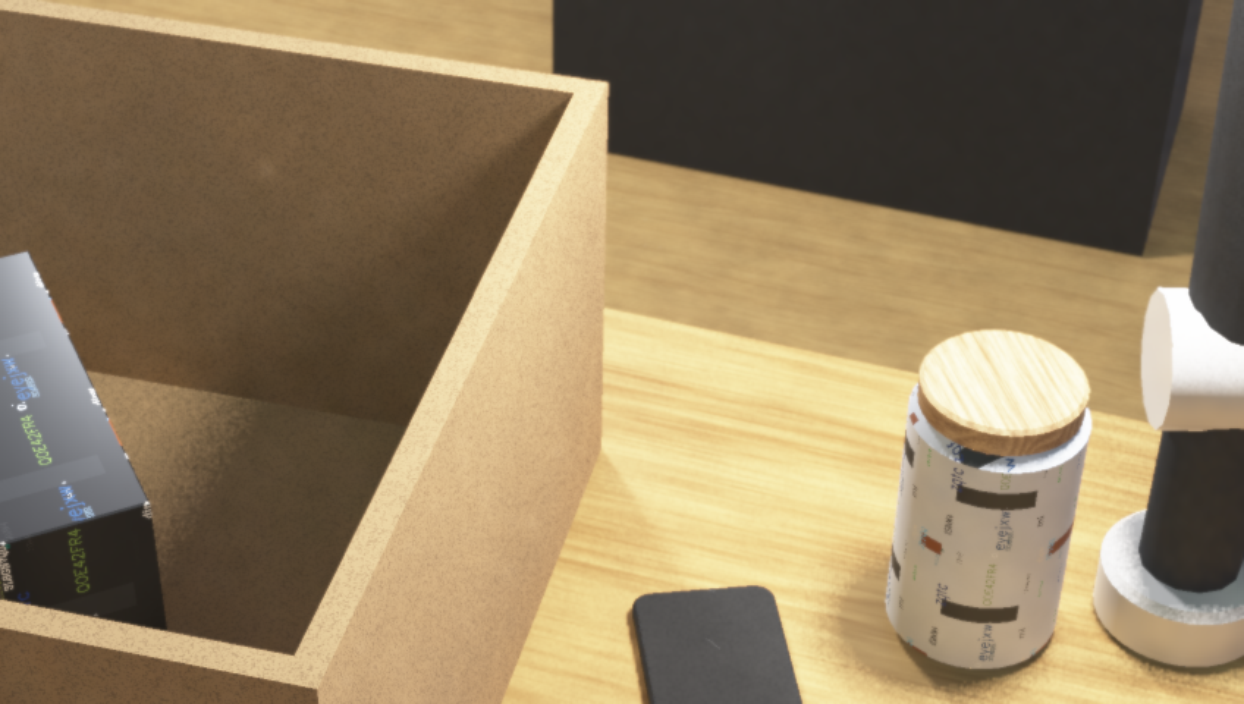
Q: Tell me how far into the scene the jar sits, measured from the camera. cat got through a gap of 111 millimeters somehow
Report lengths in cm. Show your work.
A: Physical span ≈ 15.7 cm
Opposite edges: (963, 666), (1011, 332)
Span in pixels = √((1011 - 963)² + (666 - 332)²) = 337 px
Focal length ≈ 2420 px
Depth = focal length · physical span / span in pixels = 2420 · 15.7 / 337 = 112.7 cm
